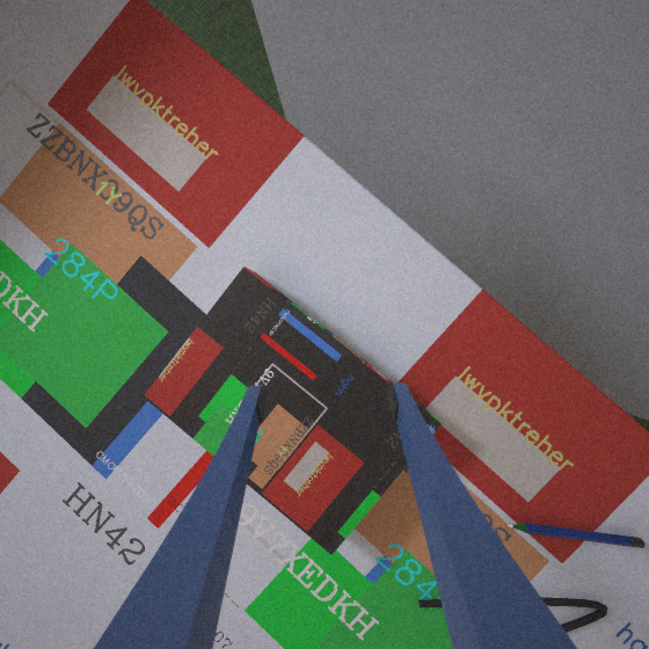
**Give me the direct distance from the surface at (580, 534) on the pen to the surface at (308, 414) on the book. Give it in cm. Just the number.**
23.9

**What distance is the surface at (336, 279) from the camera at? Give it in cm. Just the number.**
27.9

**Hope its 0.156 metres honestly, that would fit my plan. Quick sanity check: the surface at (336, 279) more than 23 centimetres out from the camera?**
yes

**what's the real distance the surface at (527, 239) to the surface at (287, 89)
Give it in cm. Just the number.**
70.2

